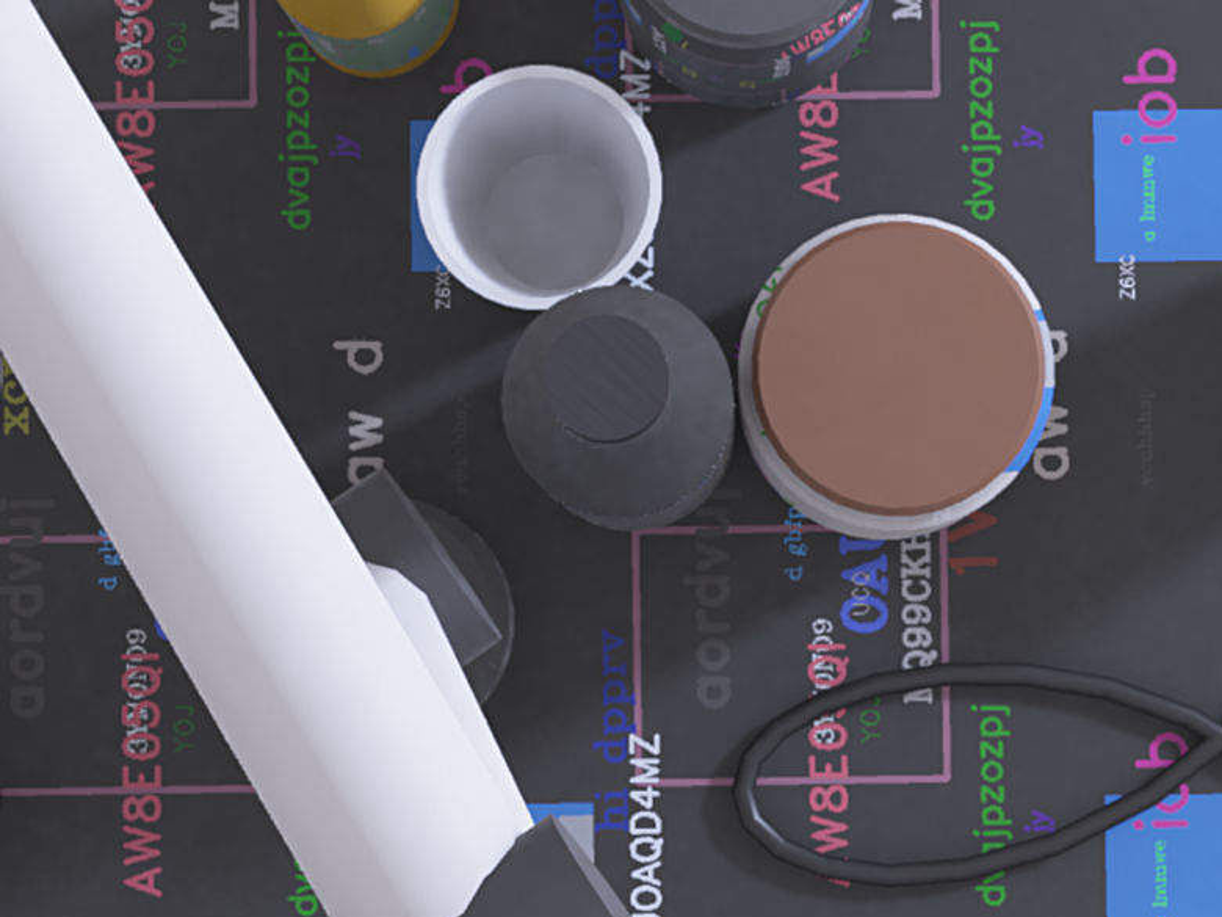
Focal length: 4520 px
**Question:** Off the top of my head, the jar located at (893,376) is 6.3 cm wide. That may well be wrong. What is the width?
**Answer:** 8.5 cm

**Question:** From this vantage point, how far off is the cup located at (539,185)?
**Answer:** 130.7 cm

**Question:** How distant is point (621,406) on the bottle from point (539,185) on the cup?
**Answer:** 24.1 cm

